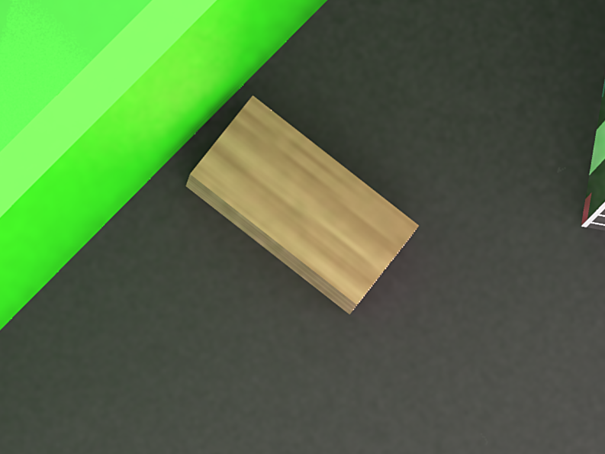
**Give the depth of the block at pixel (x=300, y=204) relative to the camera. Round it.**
114 centimetres

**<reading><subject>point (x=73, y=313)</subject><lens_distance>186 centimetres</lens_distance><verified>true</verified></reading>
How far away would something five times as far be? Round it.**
930 centimetres

